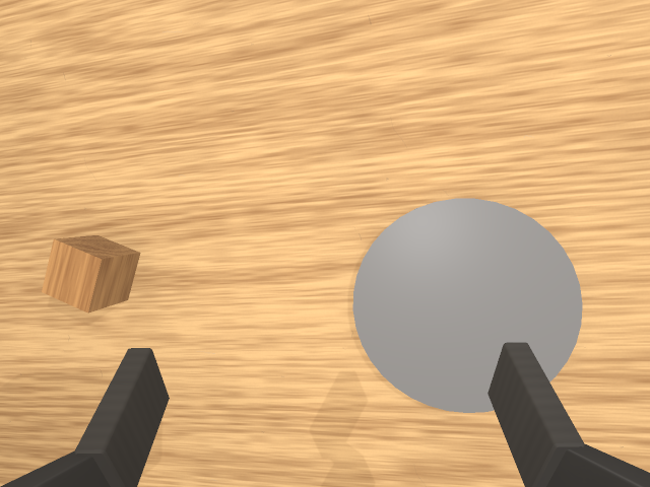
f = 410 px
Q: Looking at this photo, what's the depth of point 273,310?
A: 19.6 cm
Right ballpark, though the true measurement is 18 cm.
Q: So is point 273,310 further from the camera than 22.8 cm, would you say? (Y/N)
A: N
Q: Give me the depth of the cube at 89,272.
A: 17 cm
